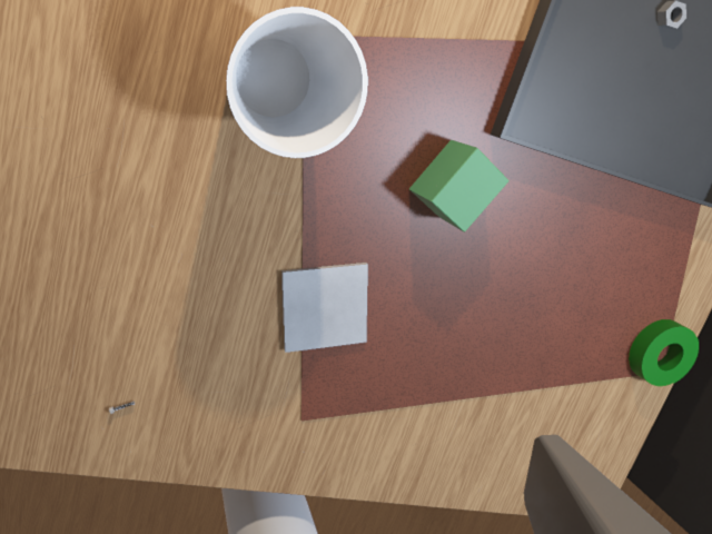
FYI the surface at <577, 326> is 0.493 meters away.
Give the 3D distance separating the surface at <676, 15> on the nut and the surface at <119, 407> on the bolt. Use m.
0.456
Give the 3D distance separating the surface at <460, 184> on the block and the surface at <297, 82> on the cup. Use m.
0.116
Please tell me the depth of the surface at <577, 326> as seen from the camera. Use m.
0.493
